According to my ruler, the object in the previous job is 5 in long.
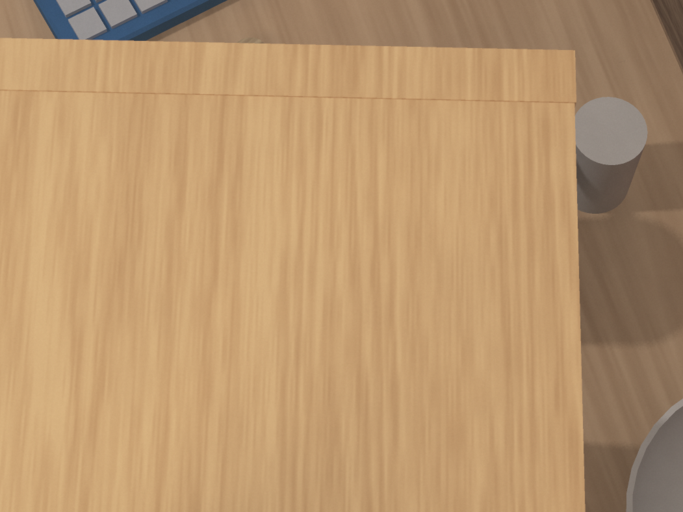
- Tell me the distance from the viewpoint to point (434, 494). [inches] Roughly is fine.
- ~21 in
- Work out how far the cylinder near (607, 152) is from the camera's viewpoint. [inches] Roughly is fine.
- ~38 in
